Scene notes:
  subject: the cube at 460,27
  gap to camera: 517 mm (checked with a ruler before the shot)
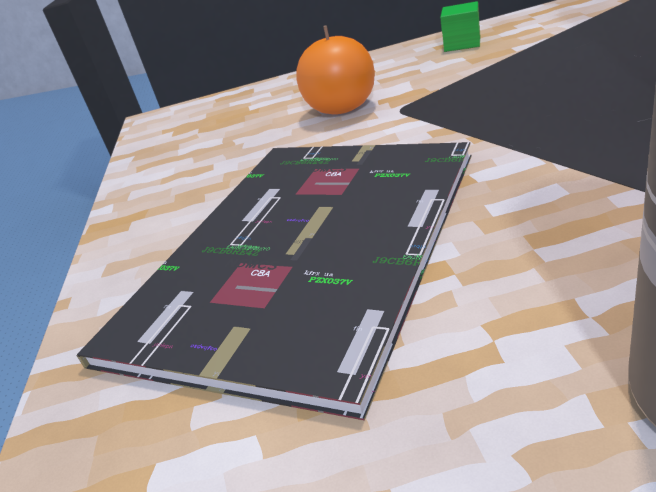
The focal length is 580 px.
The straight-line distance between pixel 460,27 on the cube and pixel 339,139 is 187 mm.
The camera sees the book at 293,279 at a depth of 275 mm.
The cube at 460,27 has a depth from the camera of 517 mm.
